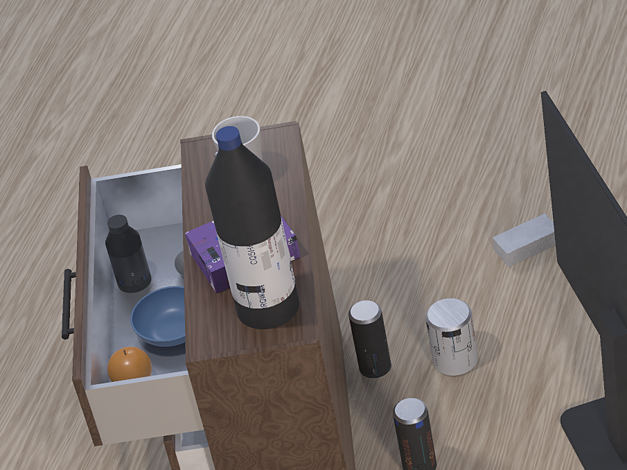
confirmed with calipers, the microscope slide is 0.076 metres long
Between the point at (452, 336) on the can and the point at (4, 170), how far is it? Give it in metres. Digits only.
1.06
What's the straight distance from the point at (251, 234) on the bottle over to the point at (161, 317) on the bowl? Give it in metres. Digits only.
0.42
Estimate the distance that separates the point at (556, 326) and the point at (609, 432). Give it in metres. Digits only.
0.28
